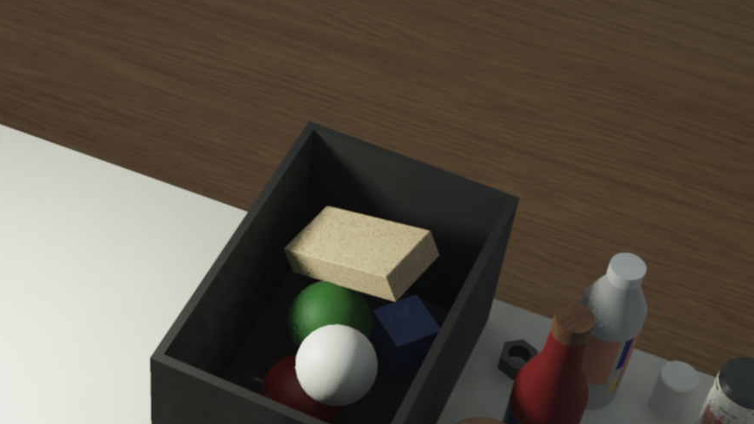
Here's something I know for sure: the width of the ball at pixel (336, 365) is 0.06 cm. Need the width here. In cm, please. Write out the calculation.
0.06 cm can't be right, so I'll go by the picture.
Distance from the camera ≈ 123.3 cm
Opposite edges: (296, 365), (376, 365)
Span in the image = 376 - 296 = 80 px
Focal length ≈ 1530 px
Real span = distance from the camera * span in the image / focal length = 123.3 * 80 / 1530 = 6.4 cm
